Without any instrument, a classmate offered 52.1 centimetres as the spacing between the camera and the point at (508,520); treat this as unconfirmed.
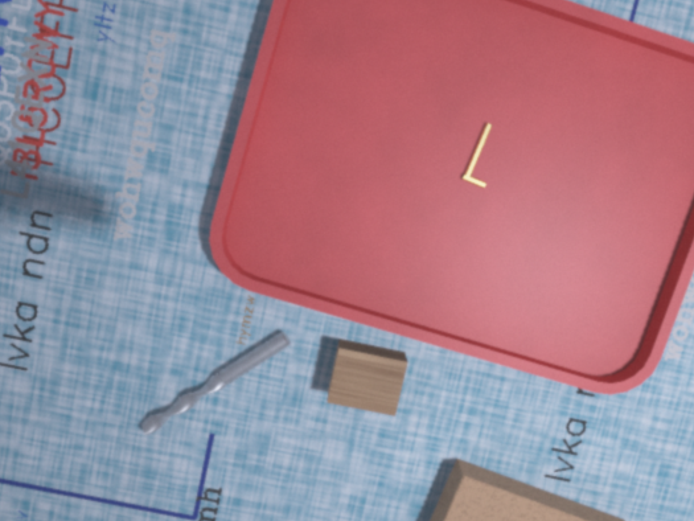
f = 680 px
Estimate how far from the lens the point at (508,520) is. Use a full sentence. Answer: Along the camera's viewing axis, the point at (508,520) is 41.7 centimetres out.
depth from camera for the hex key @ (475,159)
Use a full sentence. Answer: The distance from the camera to the hex key @ (475,159) is 40.4 centimetres.
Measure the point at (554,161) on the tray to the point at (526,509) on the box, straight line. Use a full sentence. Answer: In the real scene, the point at (554,161) on the tray and the point at (526,509) on the box are separated by 21.5 centimetres, point to point.
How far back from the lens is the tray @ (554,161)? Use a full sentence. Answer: The range from the camera to the tray @ (554,161) is 40.7 centimetres.
